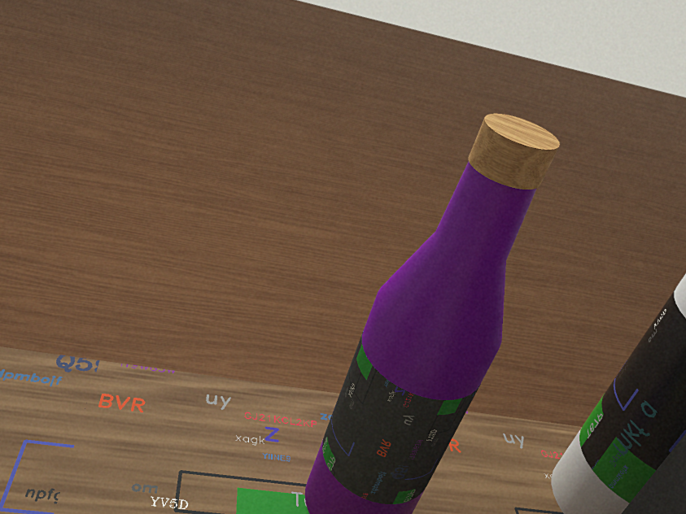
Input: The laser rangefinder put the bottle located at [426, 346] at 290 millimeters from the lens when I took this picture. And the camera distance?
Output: According to the information above, 290 millimeters.
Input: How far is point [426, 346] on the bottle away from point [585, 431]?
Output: 185 millimeters
